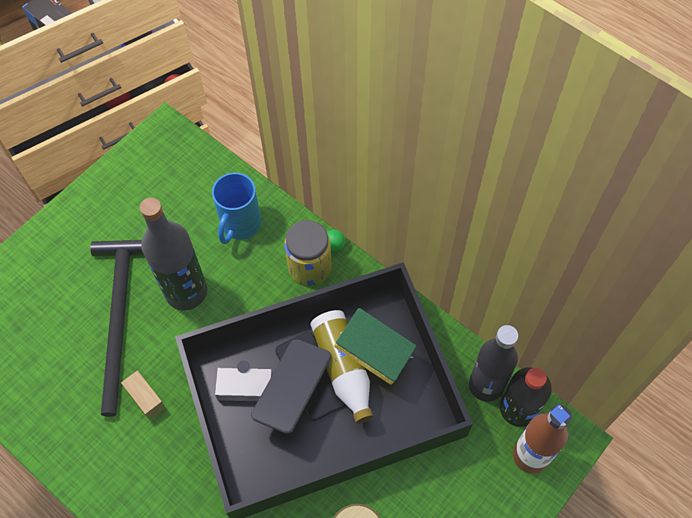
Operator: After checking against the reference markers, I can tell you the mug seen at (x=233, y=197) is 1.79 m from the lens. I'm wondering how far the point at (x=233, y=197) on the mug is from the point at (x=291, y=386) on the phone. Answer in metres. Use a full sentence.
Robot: The vector from the point at (x=291, y=386) on the phone to the point at (x=233, y=197) on the mug has a length of 0.43 m.
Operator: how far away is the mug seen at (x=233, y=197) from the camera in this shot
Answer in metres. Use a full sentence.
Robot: The depth of the mug seen at (x=233, y=197) is 1.79 m.
